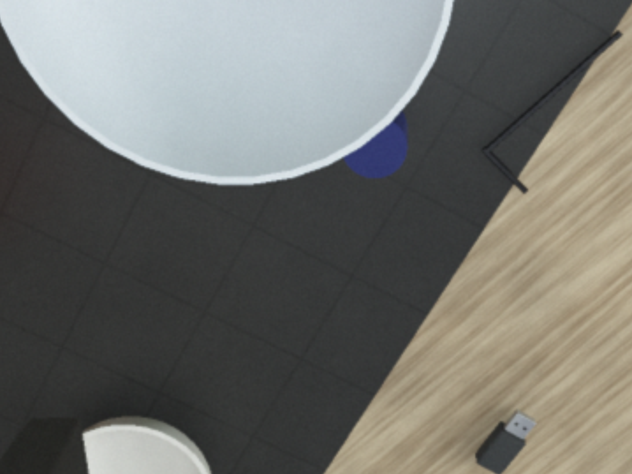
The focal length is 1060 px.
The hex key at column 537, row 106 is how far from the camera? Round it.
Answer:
The camera sees the hex key at column 537, row 106 at a depth of 48 cm.
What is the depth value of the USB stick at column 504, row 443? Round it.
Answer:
The distance between the lens and the USB stick at column 504, row 443 is 55 cm.
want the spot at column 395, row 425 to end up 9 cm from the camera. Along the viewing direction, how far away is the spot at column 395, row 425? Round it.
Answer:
Along the camera's viewing axis, the spot at column 395, row 425 is 56 cm out.
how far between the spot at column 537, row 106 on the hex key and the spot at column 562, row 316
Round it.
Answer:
The vector from the spot at column 537, row 106 on the hex key to the spot at column 562, row 316 has a length of 11 cm.
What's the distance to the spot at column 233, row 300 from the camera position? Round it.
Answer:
In camera coordinates, the spot at column 233, row 300 has a depth of 54 cm.
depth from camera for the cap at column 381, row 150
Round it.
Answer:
Relative to the camera, the cap at column 381, row 150 sits at a depth of 47 cm.
